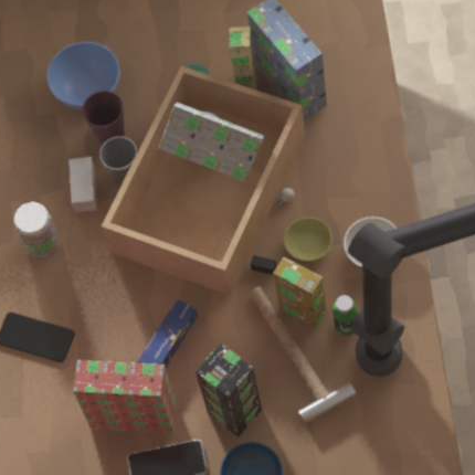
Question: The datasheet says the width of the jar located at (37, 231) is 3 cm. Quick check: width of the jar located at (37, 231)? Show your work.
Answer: Real size ~ 3.0 cm (from the question)
Answer: 3.0 cm
